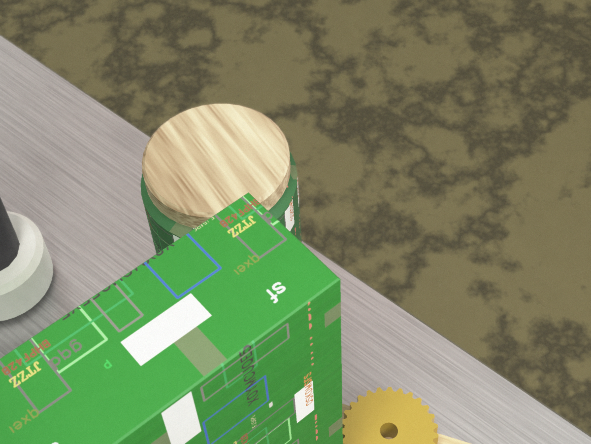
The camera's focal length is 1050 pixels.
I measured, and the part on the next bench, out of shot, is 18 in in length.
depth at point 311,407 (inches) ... 19.2
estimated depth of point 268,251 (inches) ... 17
